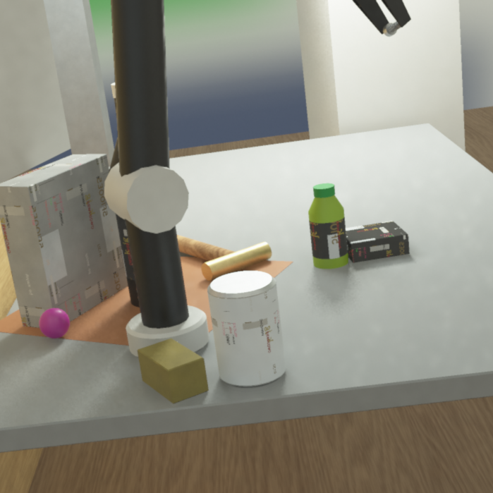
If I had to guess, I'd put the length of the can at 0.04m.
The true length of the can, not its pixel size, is 0.124m.
